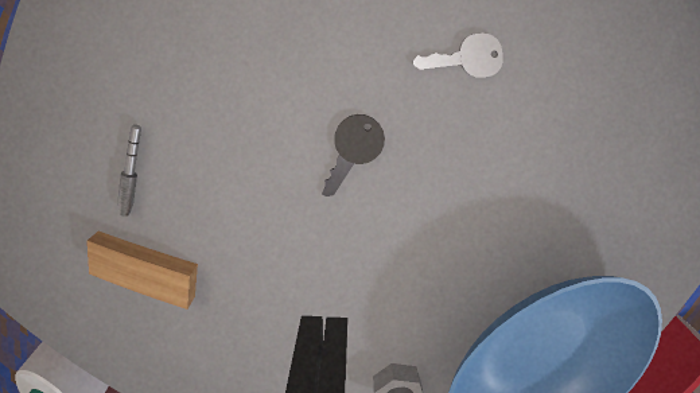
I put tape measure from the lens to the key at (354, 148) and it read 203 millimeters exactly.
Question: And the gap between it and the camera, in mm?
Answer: It's 203 millimeters.

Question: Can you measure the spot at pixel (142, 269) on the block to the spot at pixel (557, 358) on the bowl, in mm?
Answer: 302 millimeters

